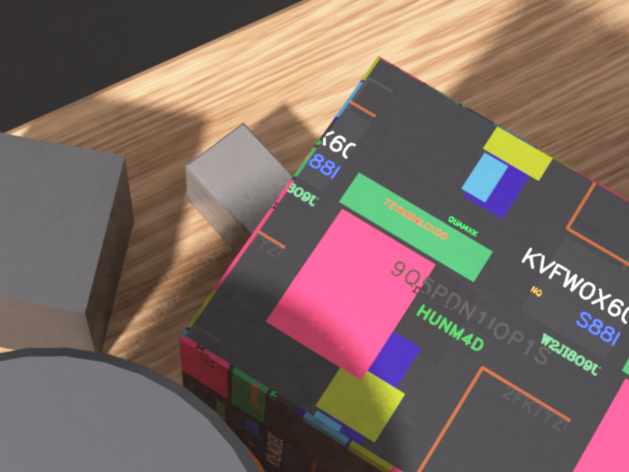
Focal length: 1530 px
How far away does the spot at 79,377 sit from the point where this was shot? 228 mm
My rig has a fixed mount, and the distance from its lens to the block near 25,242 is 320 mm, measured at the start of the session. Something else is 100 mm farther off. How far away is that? 420 mm
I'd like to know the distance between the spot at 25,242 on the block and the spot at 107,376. 99 mm
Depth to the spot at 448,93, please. 380 mm
